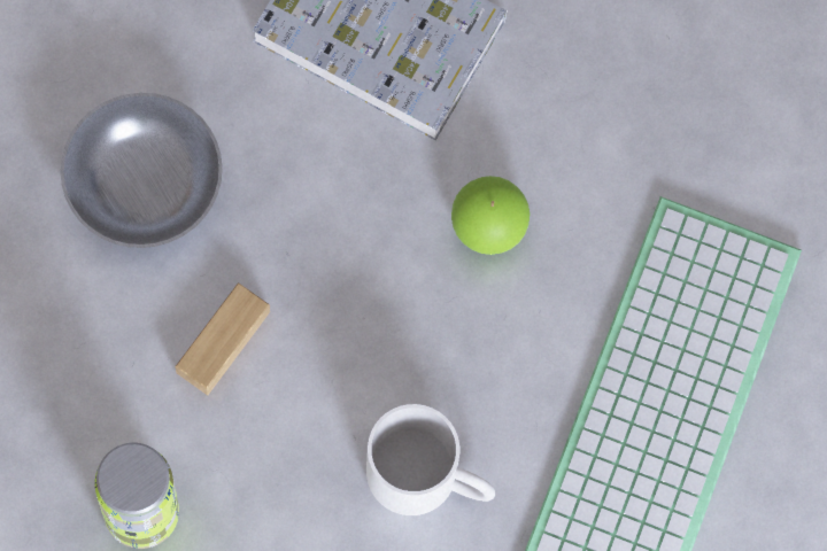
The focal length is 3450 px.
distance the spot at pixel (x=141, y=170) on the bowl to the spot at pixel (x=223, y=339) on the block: 17 cm.
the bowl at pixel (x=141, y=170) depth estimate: 300 cm.
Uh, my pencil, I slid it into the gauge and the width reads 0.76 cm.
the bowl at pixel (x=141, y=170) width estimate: 14 cm.
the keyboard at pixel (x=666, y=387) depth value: 293 cm.
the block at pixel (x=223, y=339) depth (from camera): 293 cm.
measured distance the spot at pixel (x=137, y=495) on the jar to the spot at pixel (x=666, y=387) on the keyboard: 47 cm.
